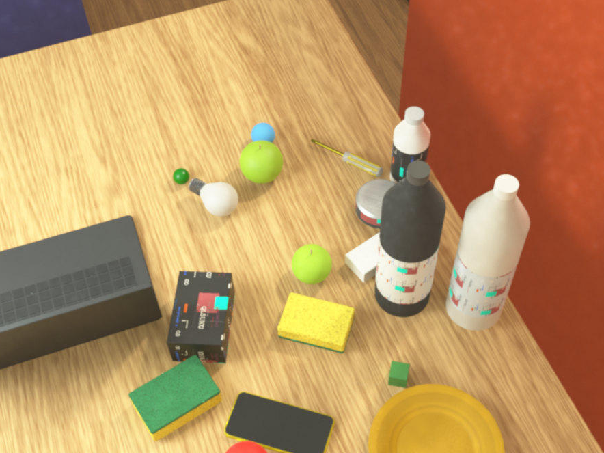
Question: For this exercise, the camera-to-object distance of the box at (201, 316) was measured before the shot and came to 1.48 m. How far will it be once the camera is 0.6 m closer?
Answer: Going by the figure you gave, it's 0.88 m.

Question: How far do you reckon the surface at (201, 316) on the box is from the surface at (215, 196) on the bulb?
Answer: It comes to 0.27 m.

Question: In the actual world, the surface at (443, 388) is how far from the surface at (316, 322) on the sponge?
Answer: I get 0.24 m.

